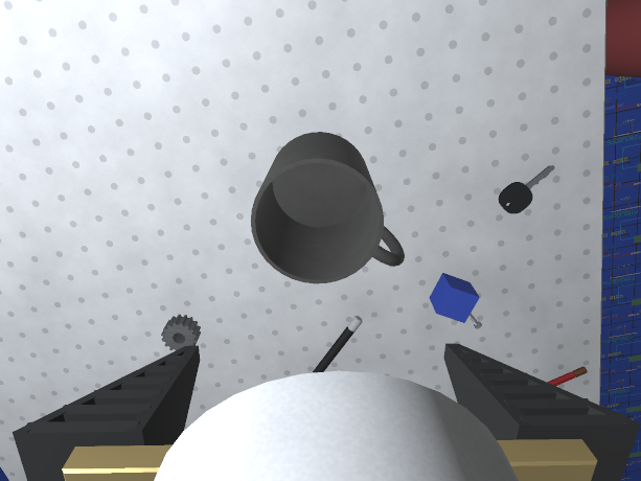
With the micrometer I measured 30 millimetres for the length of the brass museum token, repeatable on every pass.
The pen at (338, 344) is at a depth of 460 millimetres.
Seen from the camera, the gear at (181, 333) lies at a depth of 447 millimetres.
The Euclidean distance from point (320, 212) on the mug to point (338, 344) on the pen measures 142 millimetres.
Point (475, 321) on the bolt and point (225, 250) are 258 millimetres apart.
